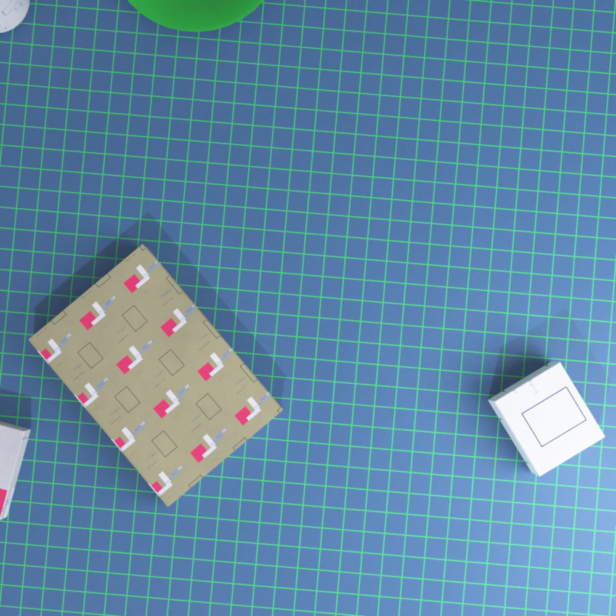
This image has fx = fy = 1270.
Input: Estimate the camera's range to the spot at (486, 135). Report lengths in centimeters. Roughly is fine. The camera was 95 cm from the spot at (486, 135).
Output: The stated value is 95 cm.
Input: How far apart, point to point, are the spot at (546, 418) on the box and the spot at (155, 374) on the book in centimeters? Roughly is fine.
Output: 28 cm
